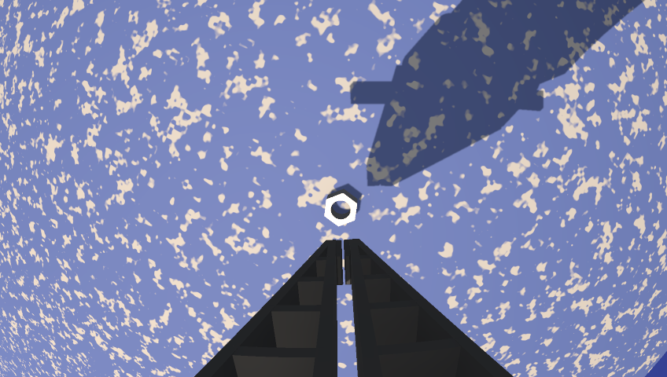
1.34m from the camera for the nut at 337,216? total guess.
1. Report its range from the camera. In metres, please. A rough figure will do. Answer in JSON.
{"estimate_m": 0.18}
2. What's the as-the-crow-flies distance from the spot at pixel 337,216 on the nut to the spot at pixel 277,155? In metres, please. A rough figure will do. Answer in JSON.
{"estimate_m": 0.05}
